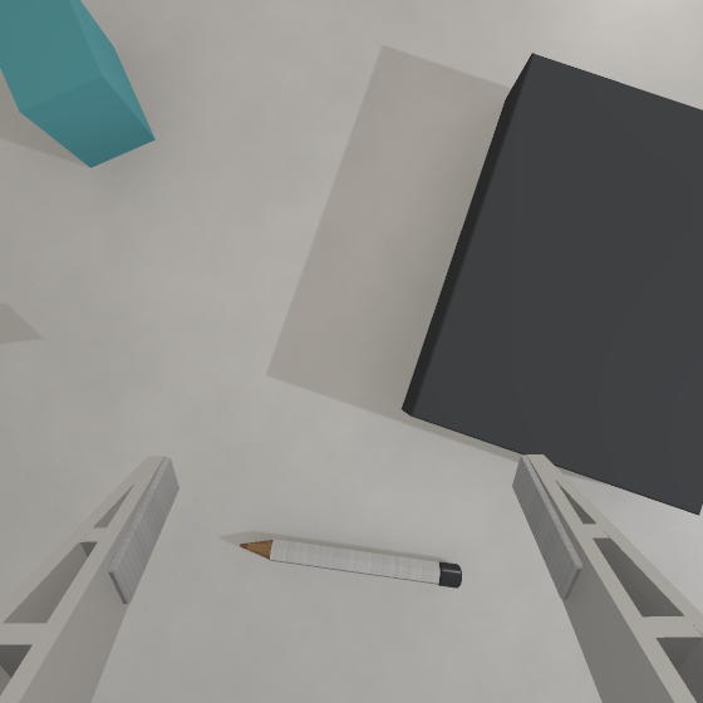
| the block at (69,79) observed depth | 171 mm |
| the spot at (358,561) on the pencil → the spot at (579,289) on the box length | 158 mm |
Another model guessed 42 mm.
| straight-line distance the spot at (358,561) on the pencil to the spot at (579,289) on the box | 158 mm |
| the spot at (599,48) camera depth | 223 mm |
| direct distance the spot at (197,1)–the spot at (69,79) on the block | 95 mm |
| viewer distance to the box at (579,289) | 182 mm |
